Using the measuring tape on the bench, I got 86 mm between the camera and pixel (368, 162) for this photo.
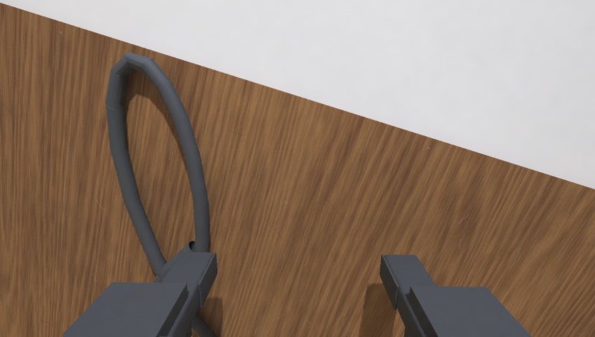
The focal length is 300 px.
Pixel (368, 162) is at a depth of 86 mm.
